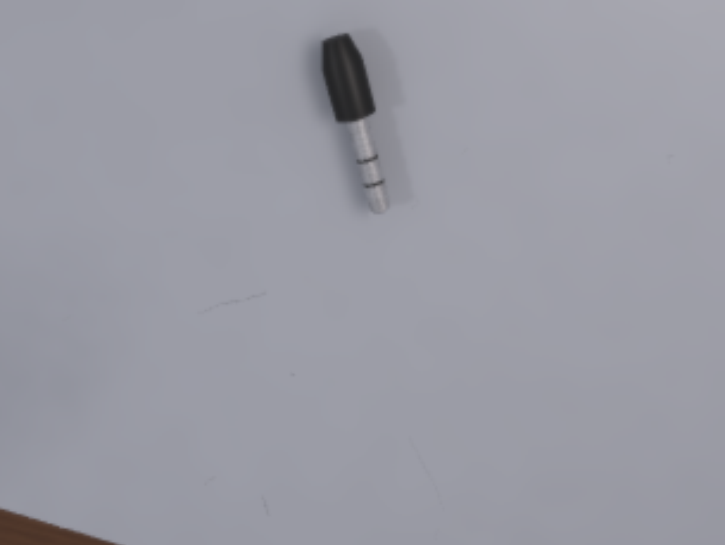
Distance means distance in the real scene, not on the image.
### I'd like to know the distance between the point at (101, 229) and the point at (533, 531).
about 0.188 m

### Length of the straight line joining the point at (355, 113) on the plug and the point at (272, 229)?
about 0.048 m

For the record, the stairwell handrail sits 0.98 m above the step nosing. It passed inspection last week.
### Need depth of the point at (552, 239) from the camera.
about 0.297 m

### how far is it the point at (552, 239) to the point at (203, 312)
about 0.113 m

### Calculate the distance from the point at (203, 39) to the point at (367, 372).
about 0.118 m

